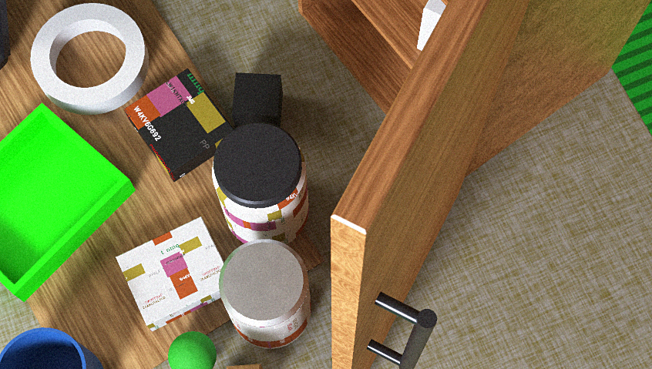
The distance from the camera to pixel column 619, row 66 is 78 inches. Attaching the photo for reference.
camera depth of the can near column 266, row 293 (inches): 31.2
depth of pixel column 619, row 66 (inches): 78
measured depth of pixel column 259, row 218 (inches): 32.4
